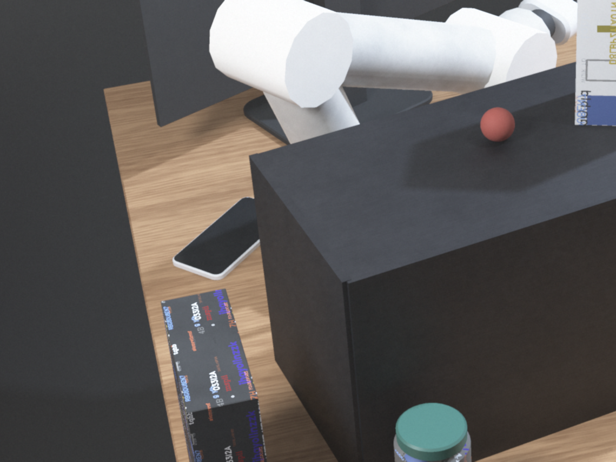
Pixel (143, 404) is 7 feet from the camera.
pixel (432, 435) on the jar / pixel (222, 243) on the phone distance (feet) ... 1.4
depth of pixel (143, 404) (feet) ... 7
